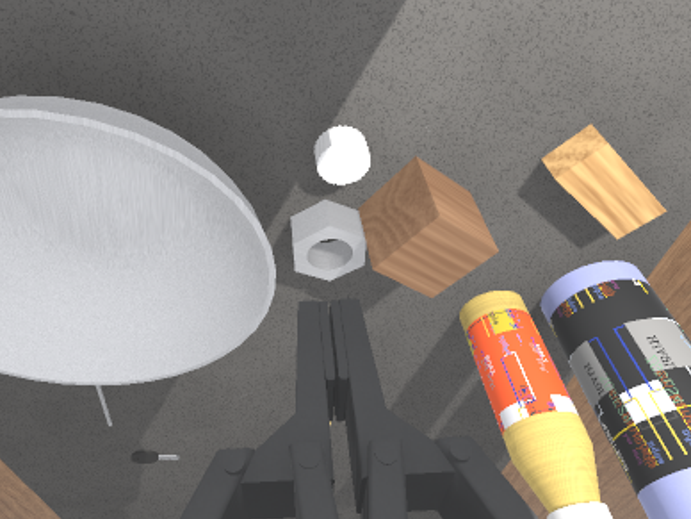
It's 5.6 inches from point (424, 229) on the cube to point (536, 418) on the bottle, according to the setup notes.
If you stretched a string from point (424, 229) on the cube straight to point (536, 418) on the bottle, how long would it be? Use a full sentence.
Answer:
The straight-line distance between point (424, 229) on the cube and point (536, 418) on the bottle is 5.6 inches.
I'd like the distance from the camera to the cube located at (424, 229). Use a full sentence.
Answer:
The z-distance from the camera to the cube located at (424, 229) is 9.5 inches.
